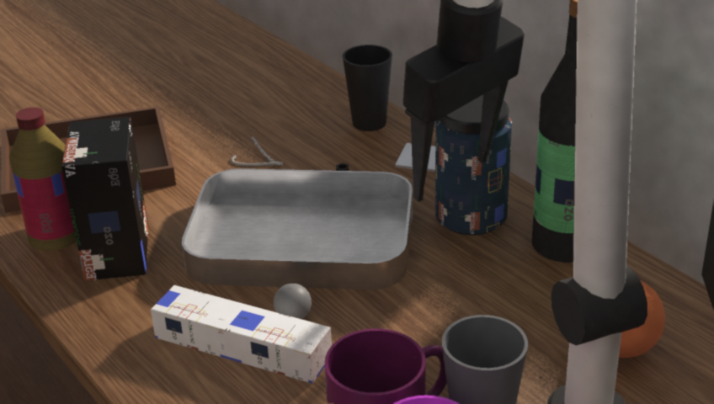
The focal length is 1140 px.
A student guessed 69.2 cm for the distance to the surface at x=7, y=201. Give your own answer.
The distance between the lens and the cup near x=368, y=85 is 149.4 cm.
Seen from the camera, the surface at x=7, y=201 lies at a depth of 139.1 cm.
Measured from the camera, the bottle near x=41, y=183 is 127.8 cm away.
